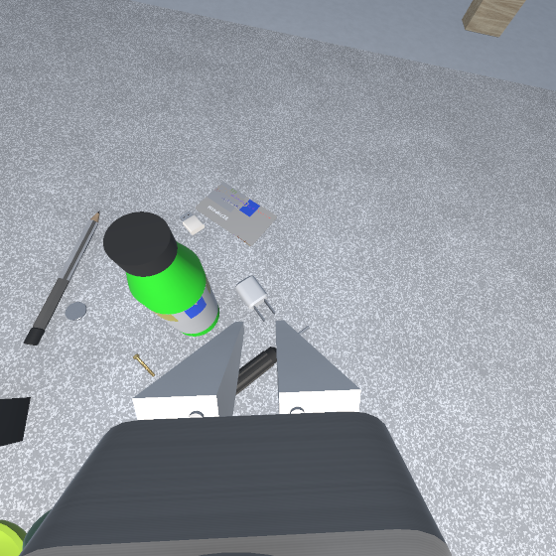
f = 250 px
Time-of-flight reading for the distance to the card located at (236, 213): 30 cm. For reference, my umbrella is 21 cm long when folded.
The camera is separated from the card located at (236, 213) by 30 cm.
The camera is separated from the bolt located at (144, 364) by 22 cm.
